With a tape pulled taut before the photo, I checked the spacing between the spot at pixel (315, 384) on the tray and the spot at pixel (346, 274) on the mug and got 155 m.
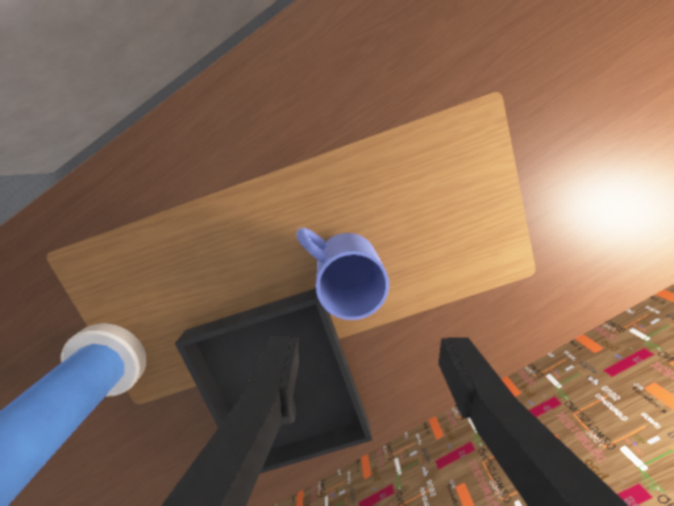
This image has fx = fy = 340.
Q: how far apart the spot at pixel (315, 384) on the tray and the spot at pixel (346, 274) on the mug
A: I think there's been a mix-up: it looks like 155 mm, not 155 m.
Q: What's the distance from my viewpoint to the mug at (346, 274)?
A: 404 mm
